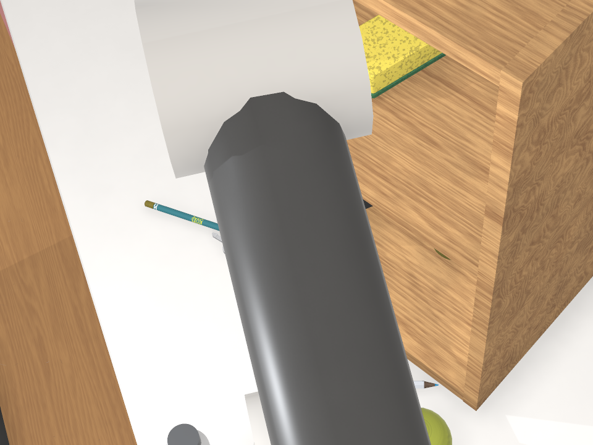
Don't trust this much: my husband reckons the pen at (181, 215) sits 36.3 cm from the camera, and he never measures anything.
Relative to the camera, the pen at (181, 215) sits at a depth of 130.3 cm.
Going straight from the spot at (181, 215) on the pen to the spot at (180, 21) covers 77.8 cm.
